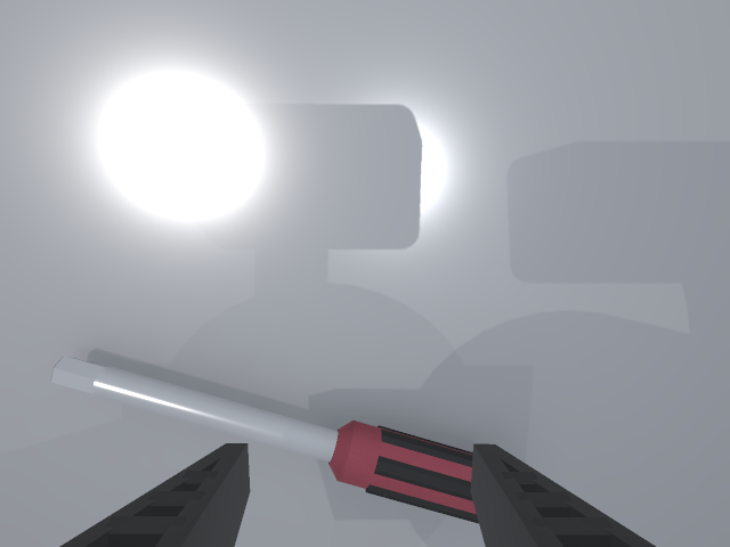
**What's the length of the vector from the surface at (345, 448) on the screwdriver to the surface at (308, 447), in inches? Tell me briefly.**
Approximately 0.3 in.

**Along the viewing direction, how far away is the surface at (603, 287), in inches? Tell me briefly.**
Approximately 4.3 in.

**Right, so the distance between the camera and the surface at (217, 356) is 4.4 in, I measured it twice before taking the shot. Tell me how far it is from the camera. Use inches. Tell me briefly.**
From what you told me, 4.4 in.

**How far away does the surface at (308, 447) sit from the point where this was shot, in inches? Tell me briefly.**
The camera is 4.1 in from the surface at (308, 447).

